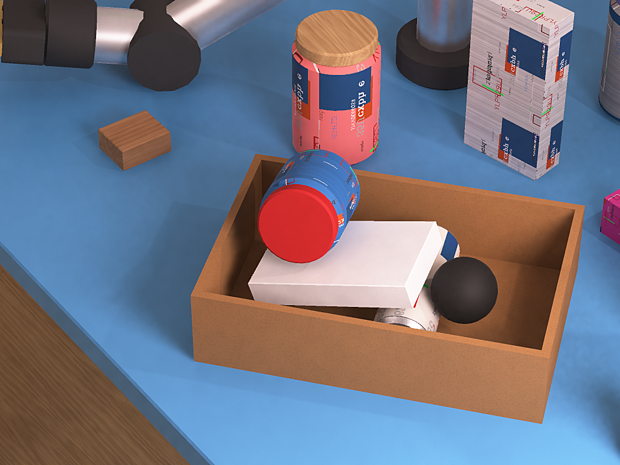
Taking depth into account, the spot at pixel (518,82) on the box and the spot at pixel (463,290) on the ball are 0.9 ft apart.
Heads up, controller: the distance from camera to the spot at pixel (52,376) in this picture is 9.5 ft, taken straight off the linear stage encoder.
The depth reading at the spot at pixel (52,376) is 9.5 ft.
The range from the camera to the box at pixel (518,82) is 5.8 ft.
